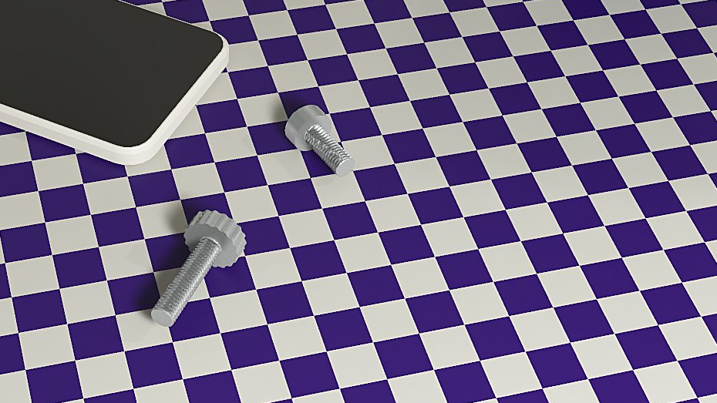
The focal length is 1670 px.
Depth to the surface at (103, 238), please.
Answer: ~548 millimeters
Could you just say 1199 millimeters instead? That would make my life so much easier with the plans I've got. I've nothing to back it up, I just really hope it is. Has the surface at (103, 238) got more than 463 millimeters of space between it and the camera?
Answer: Yes
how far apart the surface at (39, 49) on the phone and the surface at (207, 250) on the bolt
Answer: ~121 millimeters
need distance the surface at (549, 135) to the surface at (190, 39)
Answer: ~135 millimeters
